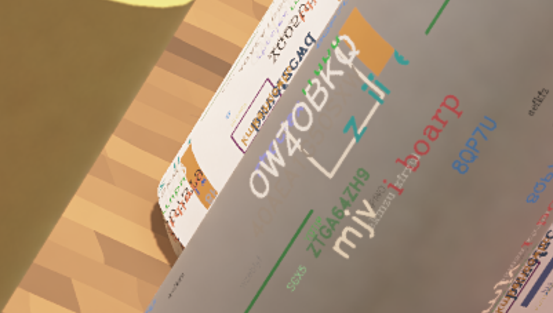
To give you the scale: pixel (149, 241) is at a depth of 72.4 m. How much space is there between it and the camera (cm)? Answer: It looks closer to 72.4 centimetres, so I'd double-check that 72.4 m.
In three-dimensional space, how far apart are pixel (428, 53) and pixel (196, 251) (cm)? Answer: I get 6.1 centimetres.
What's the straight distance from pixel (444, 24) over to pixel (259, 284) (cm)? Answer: Around 5.7 centimetres, point to point.
